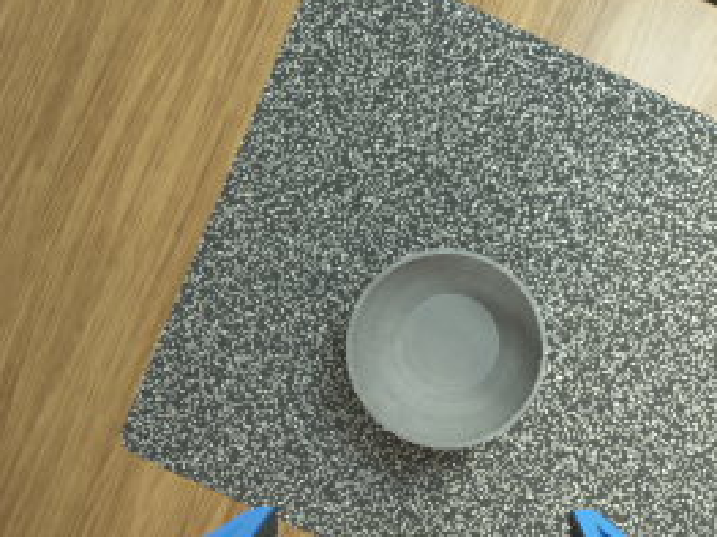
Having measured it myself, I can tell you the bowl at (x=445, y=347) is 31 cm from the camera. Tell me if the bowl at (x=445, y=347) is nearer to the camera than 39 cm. yep
